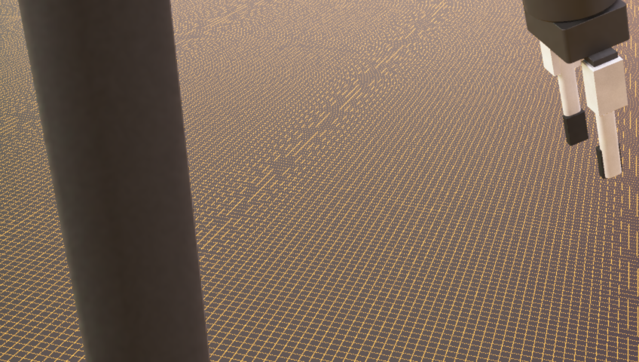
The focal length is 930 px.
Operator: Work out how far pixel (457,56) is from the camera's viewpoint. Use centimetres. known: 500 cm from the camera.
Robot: 500 cm
